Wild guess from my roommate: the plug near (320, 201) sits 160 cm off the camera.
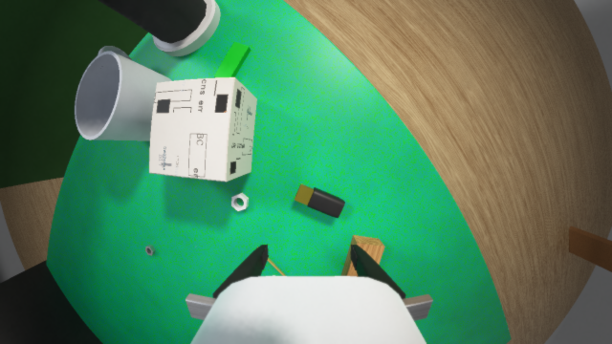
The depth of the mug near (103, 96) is 15.9 cm.
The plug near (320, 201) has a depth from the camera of 20.4 cm.
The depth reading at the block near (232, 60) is 19.9 cm.
